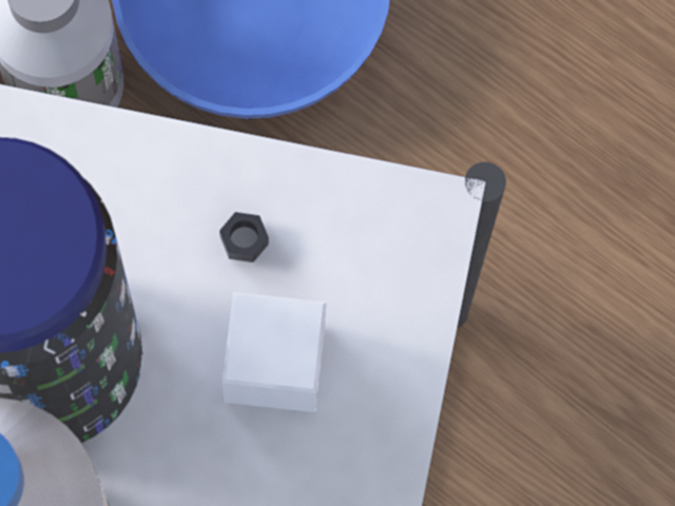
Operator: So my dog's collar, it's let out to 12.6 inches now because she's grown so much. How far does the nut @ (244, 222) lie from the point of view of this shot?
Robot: 33.1 inches from the camera.
